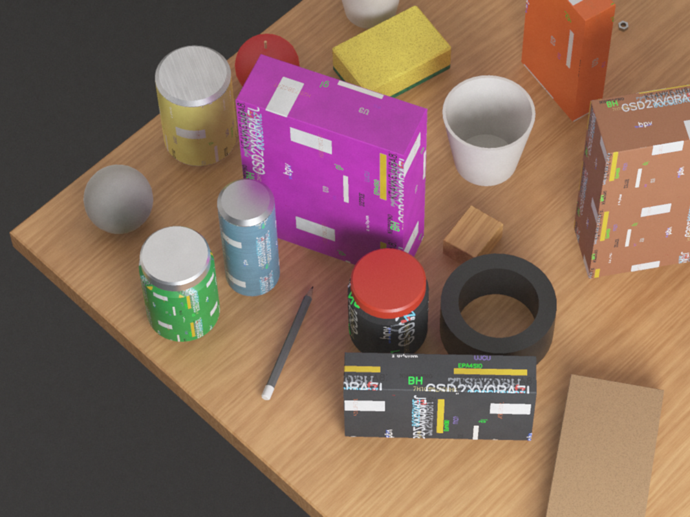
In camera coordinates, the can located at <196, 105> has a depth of 2.13 meters.
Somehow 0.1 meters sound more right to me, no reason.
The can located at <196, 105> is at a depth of 2.13 meters.
